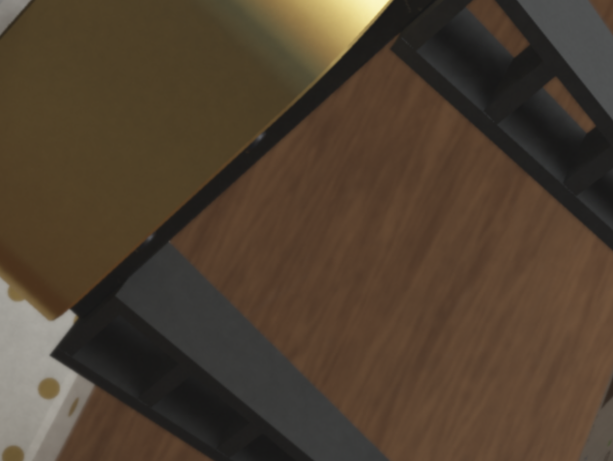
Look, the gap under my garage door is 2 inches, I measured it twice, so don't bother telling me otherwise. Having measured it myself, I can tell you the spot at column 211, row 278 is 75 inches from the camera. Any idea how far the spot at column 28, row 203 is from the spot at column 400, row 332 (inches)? roughly 57 inches
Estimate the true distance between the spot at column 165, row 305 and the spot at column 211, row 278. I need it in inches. roughly 56 inches
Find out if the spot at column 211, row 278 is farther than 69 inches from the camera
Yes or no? yes
